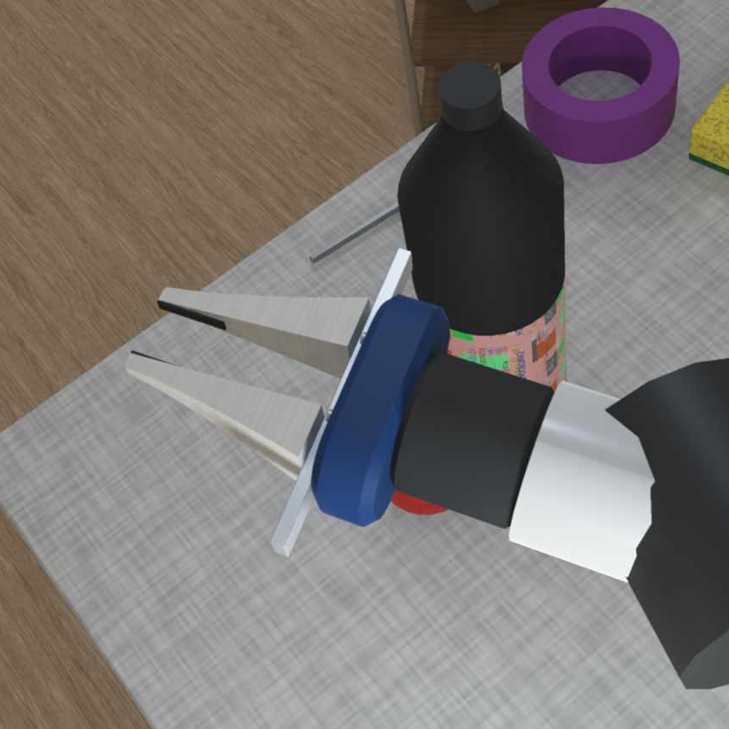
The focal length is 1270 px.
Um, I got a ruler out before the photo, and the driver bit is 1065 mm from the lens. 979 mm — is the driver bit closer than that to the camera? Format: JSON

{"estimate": false}

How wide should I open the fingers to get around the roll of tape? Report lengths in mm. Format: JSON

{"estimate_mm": 124}

